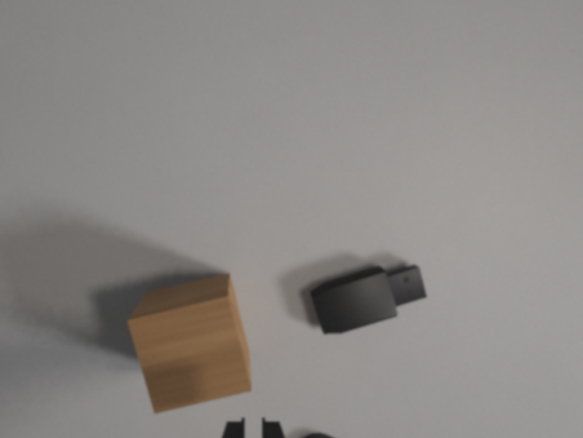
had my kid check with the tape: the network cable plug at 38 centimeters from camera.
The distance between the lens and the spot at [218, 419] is 18 centimeters.
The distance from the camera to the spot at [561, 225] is 19 centimeters.
